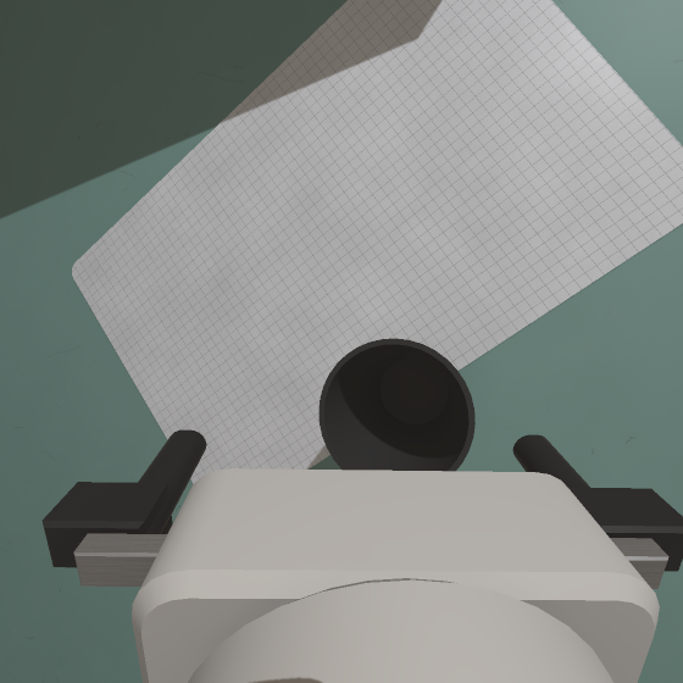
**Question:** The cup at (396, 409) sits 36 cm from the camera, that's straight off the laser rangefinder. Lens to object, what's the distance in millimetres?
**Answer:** 360 mm

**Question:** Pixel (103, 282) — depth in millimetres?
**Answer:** ~447 mm

